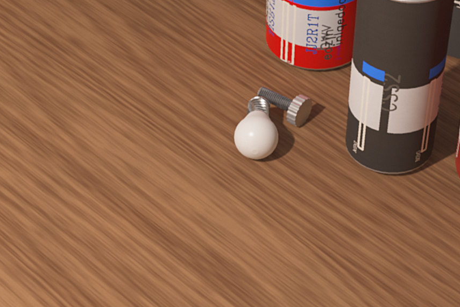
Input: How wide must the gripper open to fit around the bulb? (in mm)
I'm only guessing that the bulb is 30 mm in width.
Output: 24
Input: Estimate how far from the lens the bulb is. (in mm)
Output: 804
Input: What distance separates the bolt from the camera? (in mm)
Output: 832
